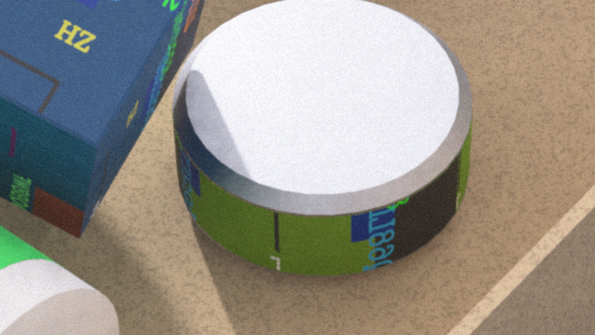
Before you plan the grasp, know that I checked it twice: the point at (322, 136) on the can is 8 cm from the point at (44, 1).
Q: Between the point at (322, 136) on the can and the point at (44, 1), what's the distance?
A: 8 cm
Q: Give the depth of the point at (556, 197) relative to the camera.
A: 56.2 cm
